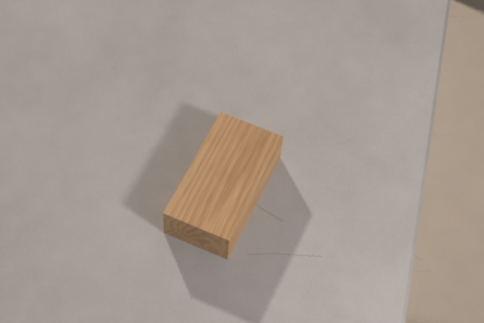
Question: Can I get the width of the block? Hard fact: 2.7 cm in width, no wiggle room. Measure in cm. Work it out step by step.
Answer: True span = 2.7 cm (from the question)
So the width is 2.7 cm.
